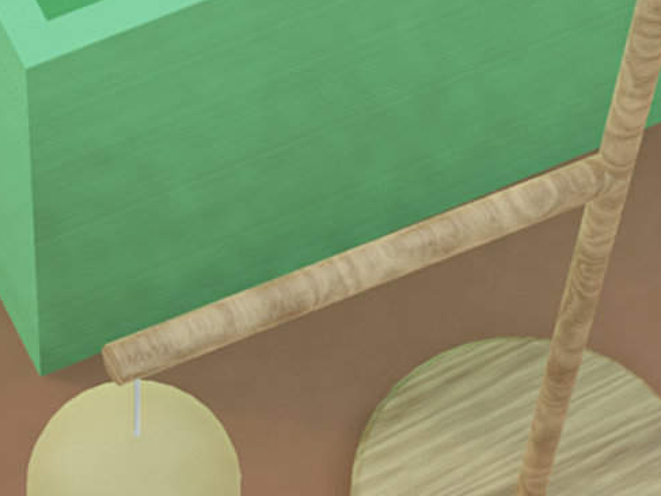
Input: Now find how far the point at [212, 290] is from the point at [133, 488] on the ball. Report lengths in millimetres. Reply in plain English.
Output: The vector from the point at [133, 488] on the ball to the point at [212, 290] has a length of 271 mm.
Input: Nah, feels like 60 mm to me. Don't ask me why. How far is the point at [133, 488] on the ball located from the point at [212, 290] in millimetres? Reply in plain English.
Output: The straight-line distance between the point at [133, 488] on the ball and the point at [212, 290] is 271 mm.
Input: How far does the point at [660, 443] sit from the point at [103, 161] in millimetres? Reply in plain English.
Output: As the crow flies, the point at [103, 161] to the point at [660, 443] is 249 mm.
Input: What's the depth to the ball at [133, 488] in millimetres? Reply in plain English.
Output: The z-distance from the camera to the ball at [133, 488] is 988 mm.
